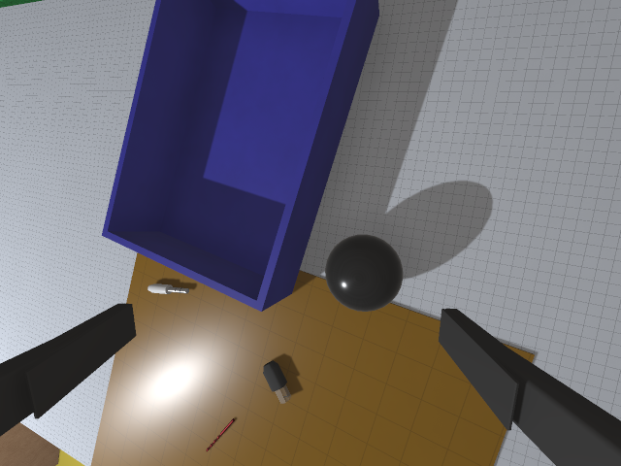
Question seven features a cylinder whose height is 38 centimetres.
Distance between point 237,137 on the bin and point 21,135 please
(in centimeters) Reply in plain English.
The distance from point 237,137 on the bin to point 21,135 is 43 centimetres.
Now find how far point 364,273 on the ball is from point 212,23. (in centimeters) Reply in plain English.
As the crow flies, point 364,273 on the ball to point 212,23 is 35 centimetres.
